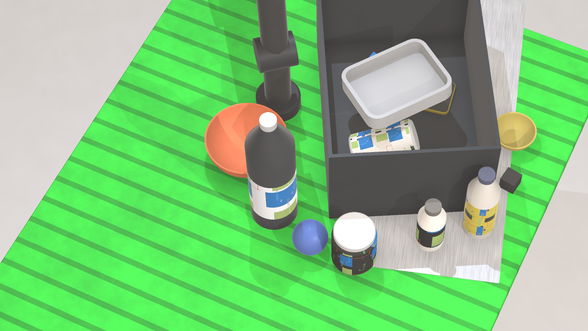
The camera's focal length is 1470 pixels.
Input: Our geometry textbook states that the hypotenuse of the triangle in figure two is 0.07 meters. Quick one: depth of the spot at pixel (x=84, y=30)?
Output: 3.82 meters
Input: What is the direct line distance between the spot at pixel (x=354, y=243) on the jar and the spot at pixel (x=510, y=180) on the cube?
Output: 0.35 meters
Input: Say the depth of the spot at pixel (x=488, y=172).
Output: 2.56 meters
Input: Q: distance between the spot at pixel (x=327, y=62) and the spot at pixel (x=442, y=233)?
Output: 0.46 meters
